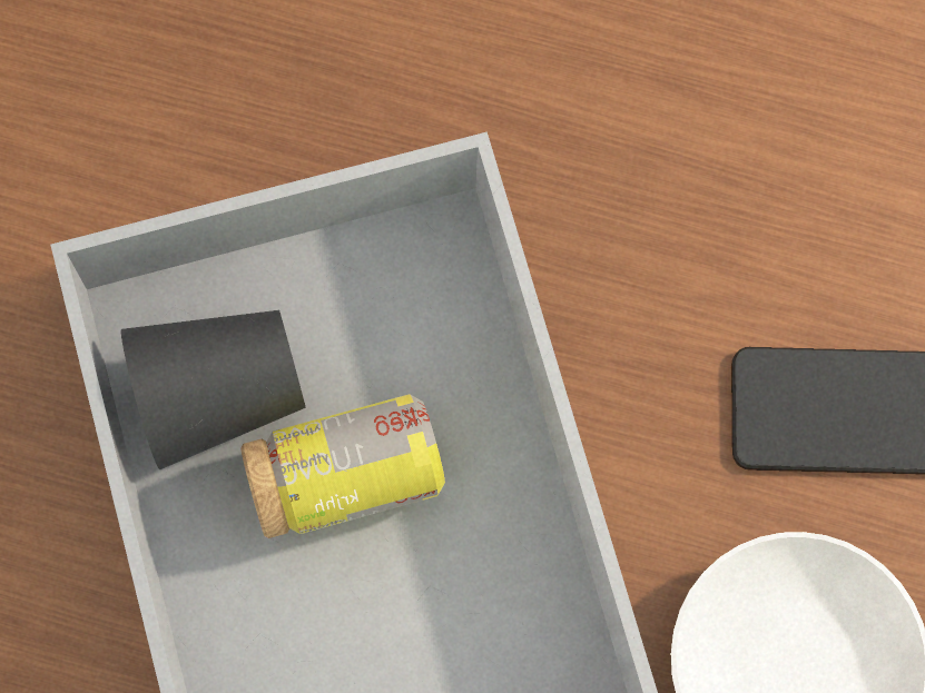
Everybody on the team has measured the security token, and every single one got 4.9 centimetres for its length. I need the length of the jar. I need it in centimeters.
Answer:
I'd say 10.7 centimetres.
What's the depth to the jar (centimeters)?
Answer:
118.6 centimetres, roughly.
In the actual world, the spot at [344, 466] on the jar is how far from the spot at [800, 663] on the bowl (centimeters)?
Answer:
It comes to 29.1 centimetres.
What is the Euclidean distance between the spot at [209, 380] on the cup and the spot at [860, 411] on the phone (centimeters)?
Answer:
Estimated: 39 centimetres.
